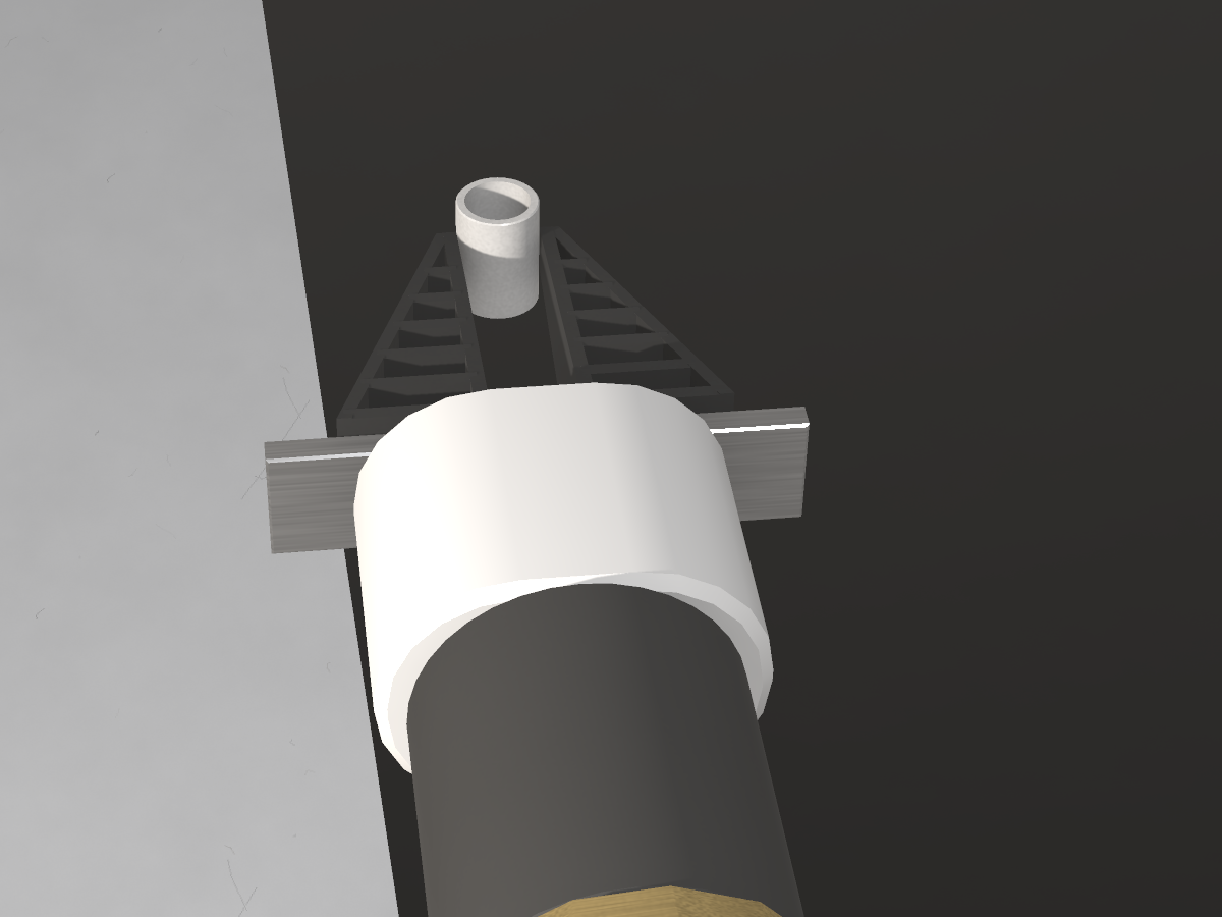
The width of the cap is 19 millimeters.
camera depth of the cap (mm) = 725
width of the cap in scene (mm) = 19
